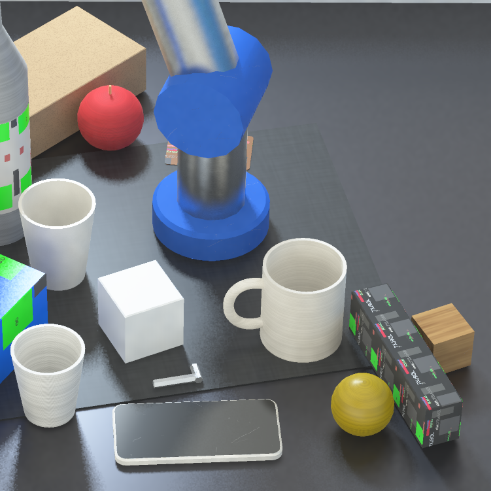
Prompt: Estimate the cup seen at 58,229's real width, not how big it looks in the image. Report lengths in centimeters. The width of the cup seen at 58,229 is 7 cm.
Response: 7 cm

